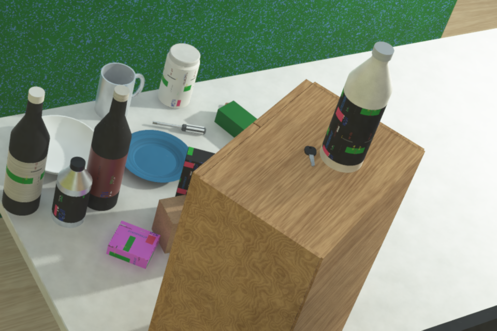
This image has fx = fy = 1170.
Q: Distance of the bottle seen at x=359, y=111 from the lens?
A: Around 1.71 meters.
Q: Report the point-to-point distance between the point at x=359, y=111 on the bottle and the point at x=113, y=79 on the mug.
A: About 1.04 meters apart.
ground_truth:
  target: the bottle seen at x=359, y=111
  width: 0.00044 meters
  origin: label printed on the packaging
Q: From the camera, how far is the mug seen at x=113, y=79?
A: Roughly 2.64 meters.
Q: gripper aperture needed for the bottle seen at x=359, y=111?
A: About 0.07 meters, going by the photo. Is 0.00044 meters a typo?
